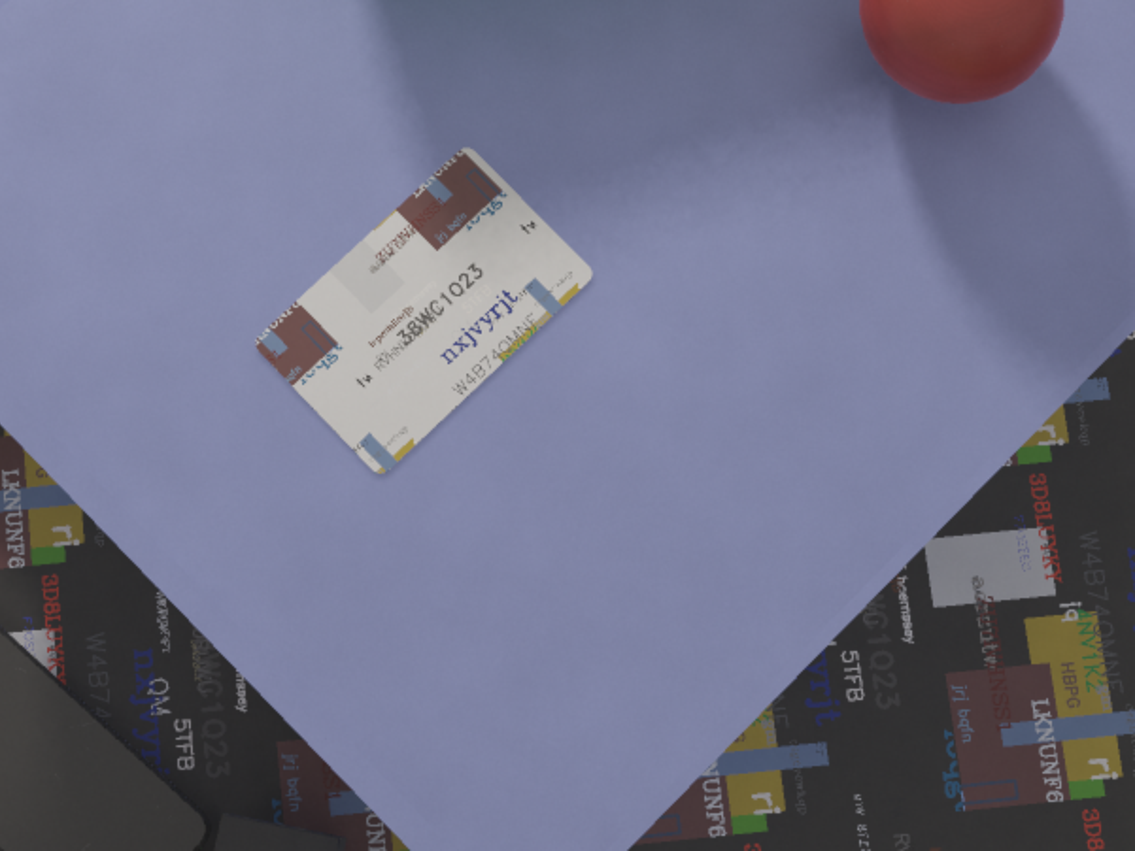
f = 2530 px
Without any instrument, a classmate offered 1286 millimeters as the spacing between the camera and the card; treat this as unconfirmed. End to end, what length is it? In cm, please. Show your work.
Distance from the camera ≈ 72.7 cm
Edges: (315, 410), (529, 208)
Apparent size = √((529 - 315)² + (410 - 208)²) = 294 px
Real size = distance from the camera × apparent size / focal length = 72.7 × 294 / 2530 = 8.4 cm
